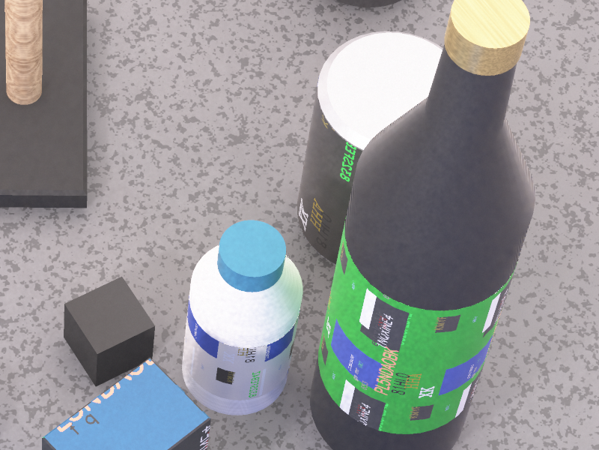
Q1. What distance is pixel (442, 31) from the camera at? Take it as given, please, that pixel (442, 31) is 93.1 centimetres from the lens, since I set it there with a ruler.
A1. 93.1 centimetres

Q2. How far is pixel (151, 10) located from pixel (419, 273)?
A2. 25.5 centimetres

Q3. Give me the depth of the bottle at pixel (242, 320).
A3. 77.7 centimetres

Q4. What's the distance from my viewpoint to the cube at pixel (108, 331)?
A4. 81.3 centimetres

